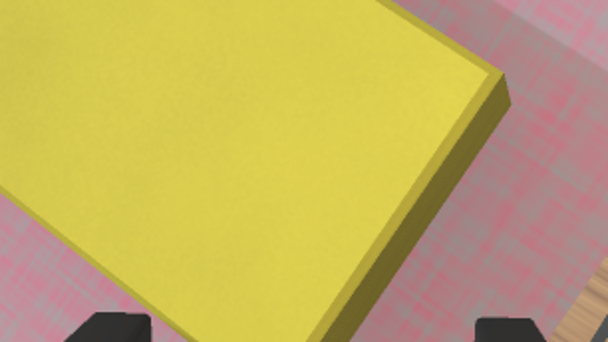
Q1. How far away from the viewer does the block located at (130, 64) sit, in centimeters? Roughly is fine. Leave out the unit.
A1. 13

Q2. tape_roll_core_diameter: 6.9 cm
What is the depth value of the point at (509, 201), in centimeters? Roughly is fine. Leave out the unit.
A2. 14

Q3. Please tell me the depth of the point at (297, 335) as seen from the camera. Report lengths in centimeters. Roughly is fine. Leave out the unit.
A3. 12

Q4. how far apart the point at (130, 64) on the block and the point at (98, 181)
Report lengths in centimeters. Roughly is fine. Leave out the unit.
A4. 2

